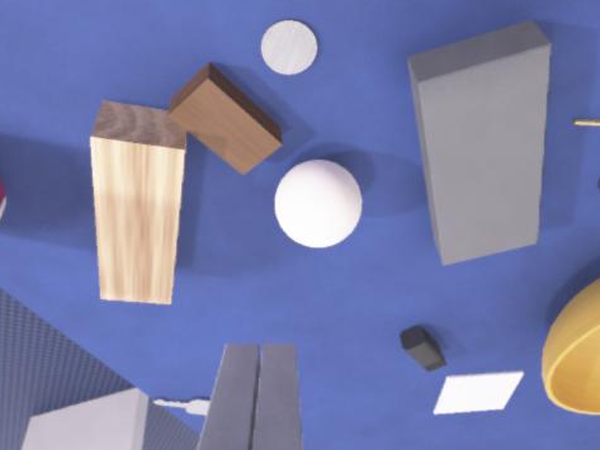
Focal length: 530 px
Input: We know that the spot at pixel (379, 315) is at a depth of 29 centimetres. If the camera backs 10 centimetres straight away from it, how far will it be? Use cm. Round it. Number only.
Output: 39
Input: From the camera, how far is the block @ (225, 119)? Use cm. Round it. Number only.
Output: 18
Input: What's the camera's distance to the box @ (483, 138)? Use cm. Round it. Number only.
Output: 19
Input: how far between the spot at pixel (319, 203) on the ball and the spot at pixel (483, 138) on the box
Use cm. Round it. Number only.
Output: 6
